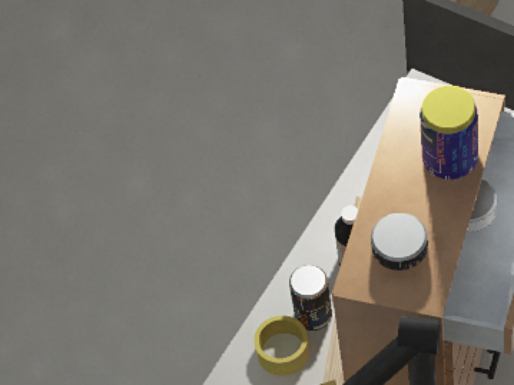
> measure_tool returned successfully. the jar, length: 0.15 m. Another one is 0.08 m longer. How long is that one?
0.23 m.
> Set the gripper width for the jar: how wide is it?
~0.09 m.
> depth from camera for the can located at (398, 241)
~3.12 m.
